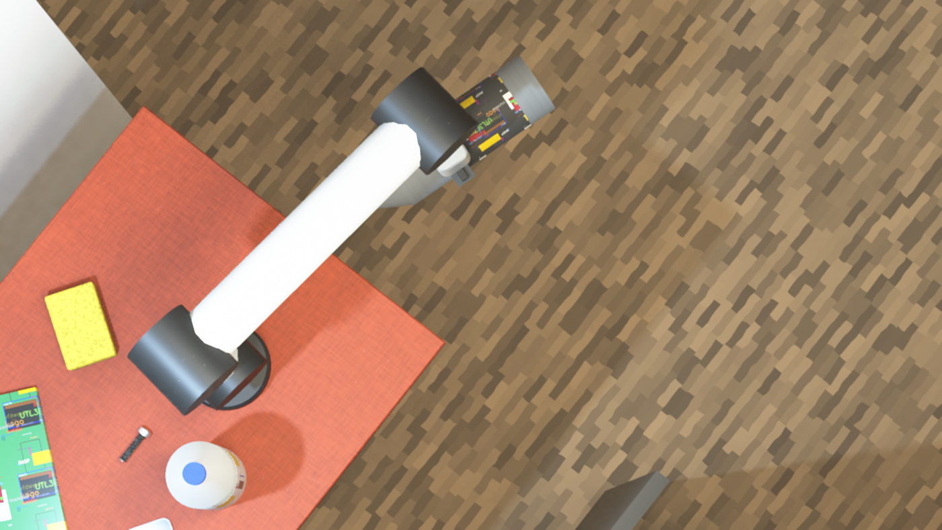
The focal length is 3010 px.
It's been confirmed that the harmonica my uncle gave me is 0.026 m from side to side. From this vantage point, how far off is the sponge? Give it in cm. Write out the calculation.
Actual span ≈ 7.2 cm
Edge pixels: (56, 334), (106, 318)
Span in the image = √((106 - 56)² + (334 - 318)²) = 52 px
Distance = focal length · actual span / span in the image = 3010 · 7.2 / 52 = 416.8 cm
